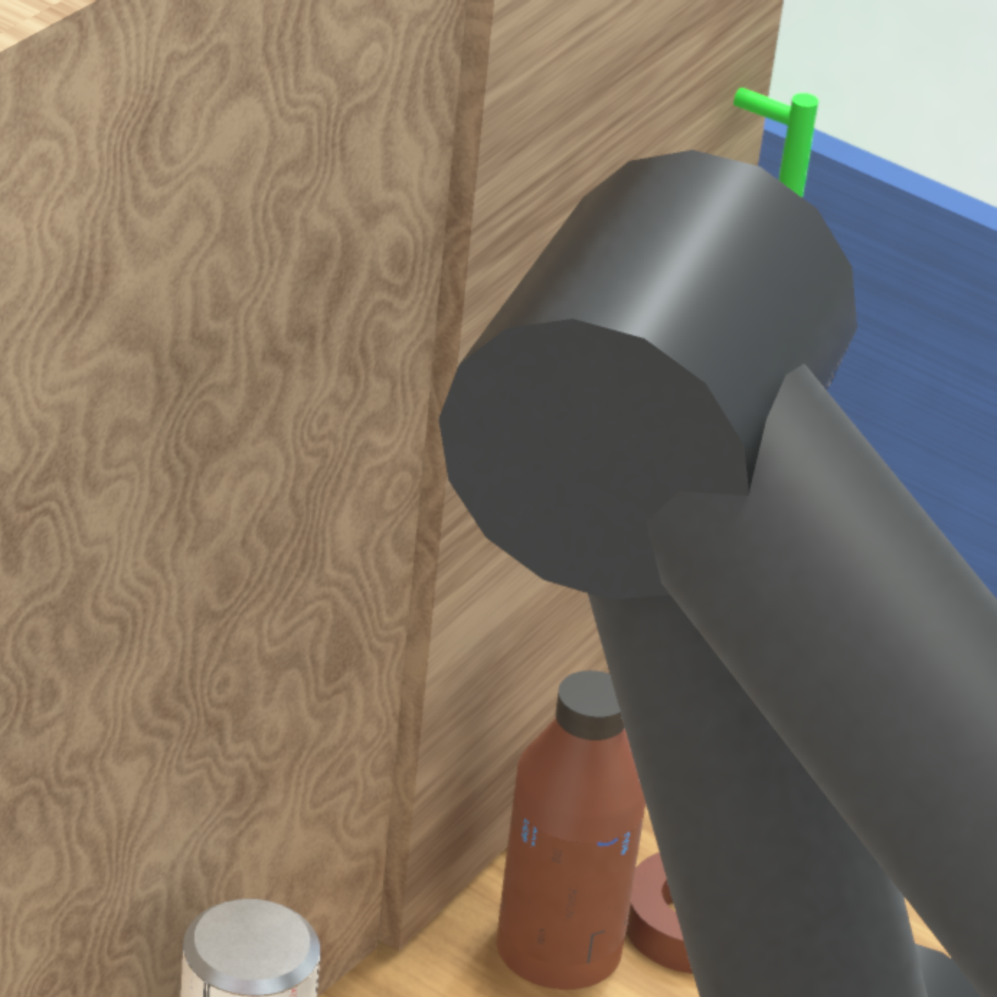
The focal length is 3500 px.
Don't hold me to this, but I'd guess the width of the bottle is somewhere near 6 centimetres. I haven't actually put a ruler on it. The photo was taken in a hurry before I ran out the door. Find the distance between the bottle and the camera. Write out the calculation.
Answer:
True size ~ 5.4 cm
Edge pixels: (510, 820), (638, 838)
Apparent size = sqrt((638 - 510)**2 + (838 - 820)**2) = 129 px
Depth = focal length * true size / apparent size = 3500 * 5.4 / 129 = 146.5 cm
